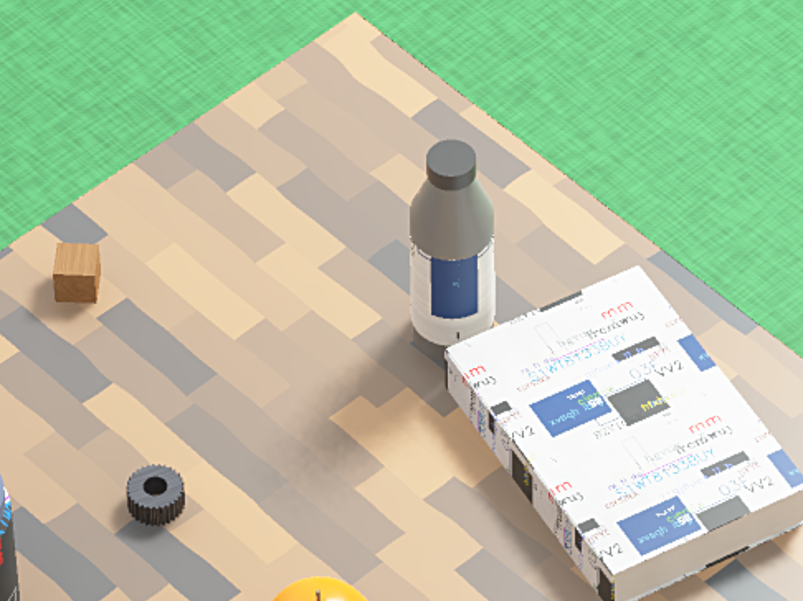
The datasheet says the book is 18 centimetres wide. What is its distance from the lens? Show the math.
Real size = 18.0 cm (as stated)
Edge pixels: (532, 505), (717, 369)
Size in the image = √((717 - 532)² + (505 - 369)²) = 230 px
Focal length ≈ 5790 px
Distance from the camera = focal length × real size / size in the image = 5790 × 18.0 / 230 = 453.1 cm
